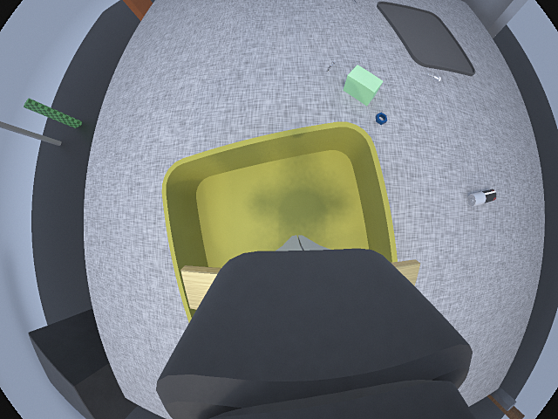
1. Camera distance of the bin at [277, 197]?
27.2 centimeters
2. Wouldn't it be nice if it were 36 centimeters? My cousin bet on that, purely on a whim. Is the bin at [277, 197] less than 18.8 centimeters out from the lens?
no
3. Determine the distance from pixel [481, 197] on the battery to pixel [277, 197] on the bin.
33.9 centimeters
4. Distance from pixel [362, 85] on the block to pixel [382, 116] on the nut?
5.9 centimeters
